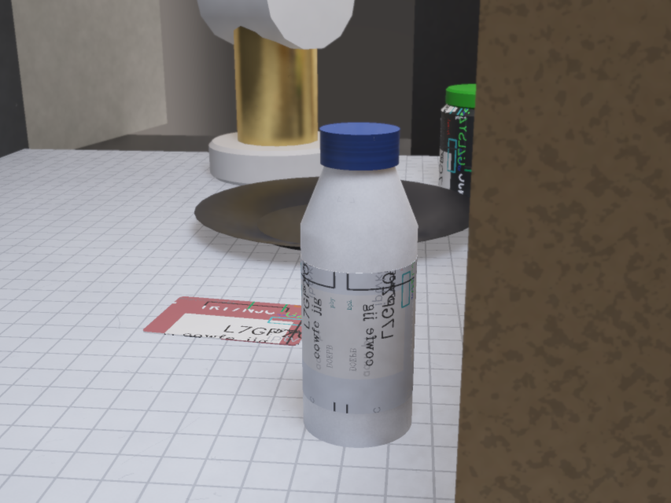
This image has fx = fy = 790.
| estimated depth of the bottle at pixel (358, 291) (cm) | 29 |
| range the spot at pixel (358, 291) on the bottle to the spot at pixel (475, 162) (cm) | 14.6 |
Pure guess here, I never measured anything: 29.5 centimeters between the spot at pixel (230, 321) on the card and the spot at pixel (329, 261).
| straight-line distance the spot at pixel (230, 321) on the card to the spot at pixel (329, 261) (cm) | 15.6 |
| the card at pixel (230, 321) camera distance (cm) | 43.1 |
